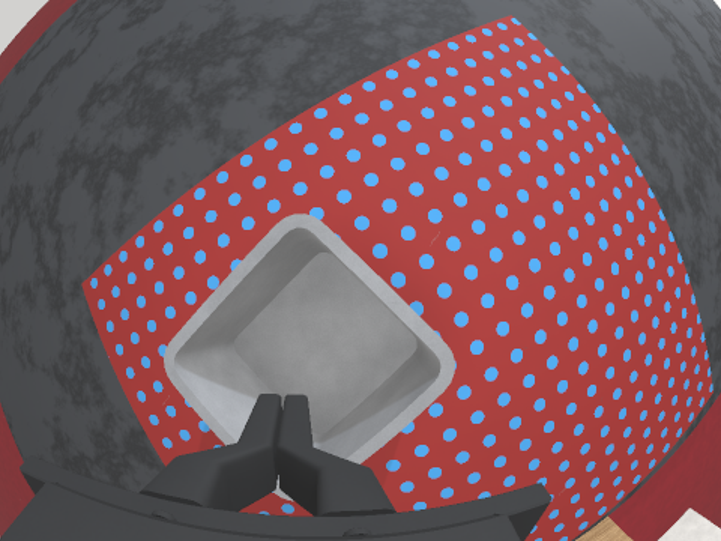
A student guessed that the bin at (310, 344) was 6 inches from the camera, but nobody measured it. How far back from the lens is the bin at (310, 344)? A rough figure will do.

8 inches.

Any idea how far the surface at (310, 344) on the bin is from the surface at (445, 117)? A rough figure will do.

7 inches.

